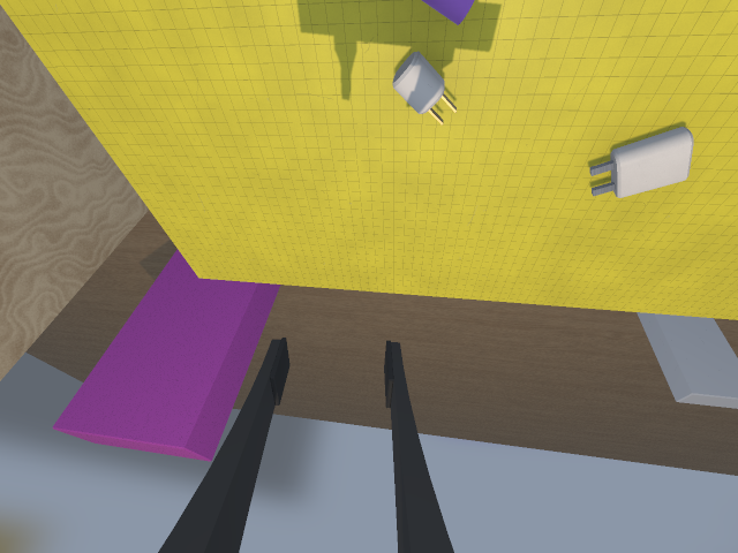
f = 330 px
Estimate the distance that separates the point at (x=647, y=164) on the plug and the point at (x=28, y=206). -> Roughly 0.686 meters
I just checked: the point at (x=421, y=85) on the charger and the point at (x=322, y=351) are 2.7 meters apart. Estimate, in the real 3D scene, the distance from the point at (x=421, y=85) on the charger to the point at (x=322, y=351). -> 2.7 meters
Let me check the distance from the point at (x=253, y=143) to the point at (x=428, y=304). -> Roughly 1.815 meters
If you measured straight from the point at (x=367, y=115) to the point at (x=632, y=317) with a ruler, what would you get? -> Roughly 2.202 meters
